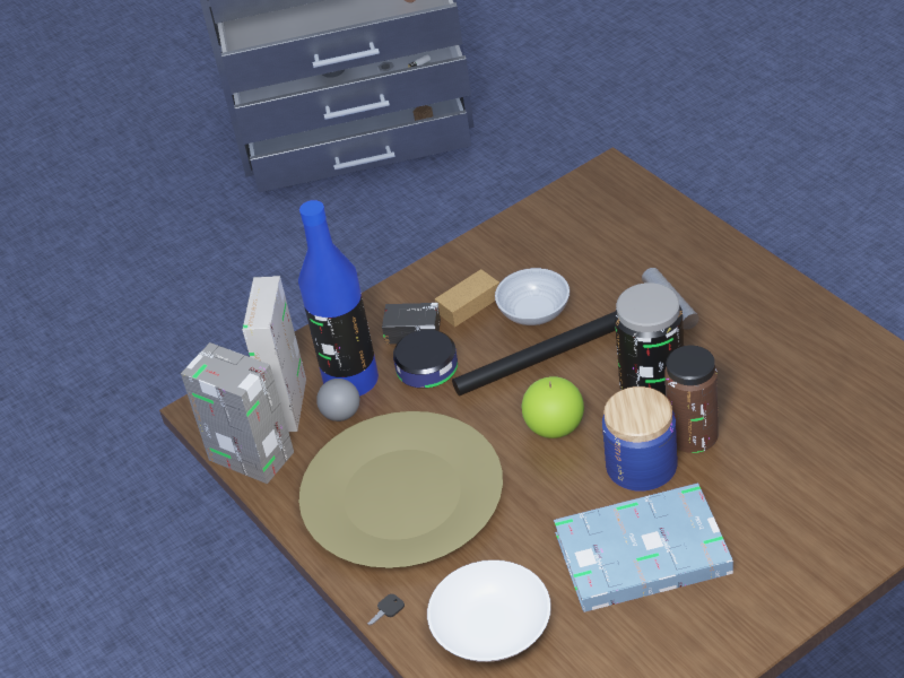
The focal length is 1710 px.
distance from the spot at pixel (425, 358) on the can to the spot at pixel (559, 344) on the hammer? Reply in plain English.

The distance from the spot at pixel (425, 358) on the can to the spot at pixel (559, 344) on the hammer is 18 centimetres.

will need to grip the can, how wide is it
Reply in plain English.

The true width of the can is 9 centimetres.

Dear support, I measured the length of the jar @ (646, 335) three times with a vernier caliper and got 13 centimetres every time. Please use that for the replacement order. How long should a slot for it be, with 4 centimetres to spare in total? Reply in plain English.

That would be 17 centimetres.

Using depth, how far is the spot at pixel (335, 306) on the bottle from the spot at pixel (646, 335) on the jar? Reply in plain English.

The spot at pixel (335, 306) on the bottle and the spot at pixel (646, 335) on the jar are 39 centimetres apart.

